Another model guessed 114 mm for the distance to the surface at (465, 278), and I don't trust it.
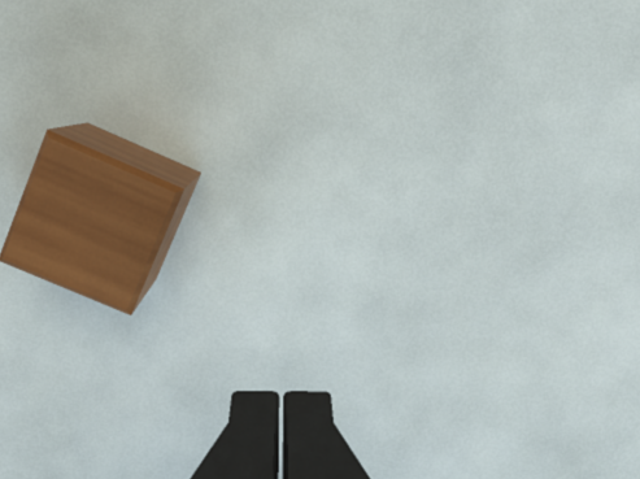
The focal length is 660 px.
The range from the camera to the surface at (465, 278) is 201 mm.
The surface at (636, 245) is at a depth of 202 mm.
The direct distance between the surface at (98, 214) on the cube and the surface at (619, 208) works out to 148 mm.
